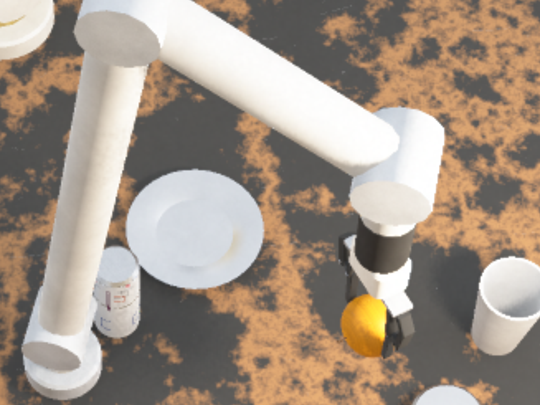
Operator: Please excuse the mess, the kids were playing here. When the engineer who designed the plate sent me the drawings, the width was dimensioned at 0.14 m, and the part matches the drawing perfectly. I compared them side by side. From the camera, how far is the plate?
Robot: 1.61 m from the camera.
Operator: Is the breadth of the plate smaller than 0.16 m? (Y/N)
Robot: Y
